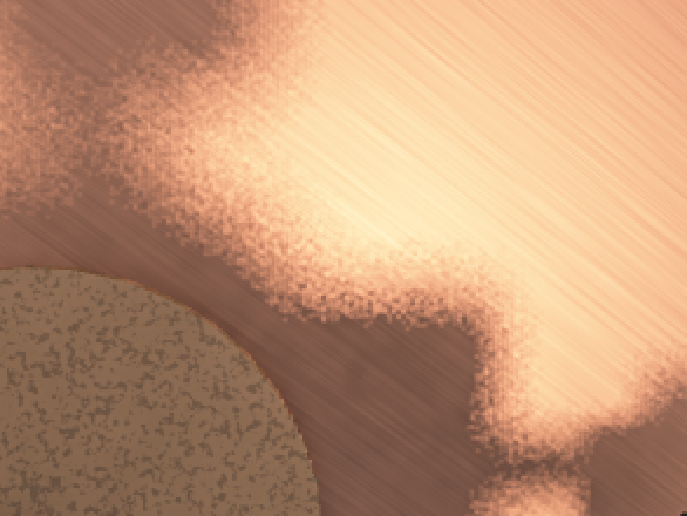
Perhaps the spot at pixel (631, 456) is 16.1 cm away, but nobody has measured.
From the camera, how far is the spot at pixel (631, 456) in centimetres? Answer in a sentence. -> The camera is 18.1 cm from the spot at pixel (631, 456).
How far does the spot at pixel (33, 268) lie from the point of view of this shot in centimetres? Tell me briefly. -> Close to 16.8 cm.
